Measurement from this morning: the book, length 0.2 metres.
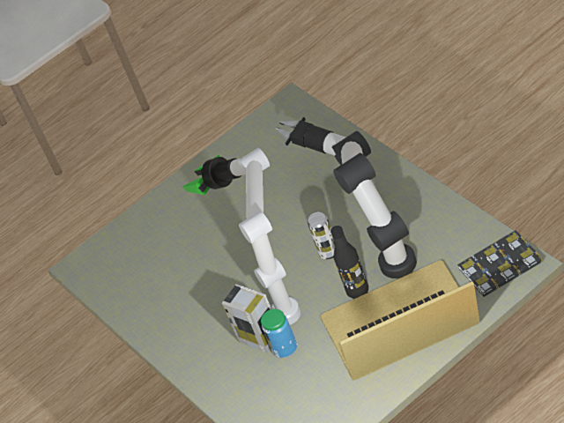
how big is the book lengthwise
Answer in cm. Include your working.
True size = 20.0 cm (as stated)
So the length is 20.0 cm.
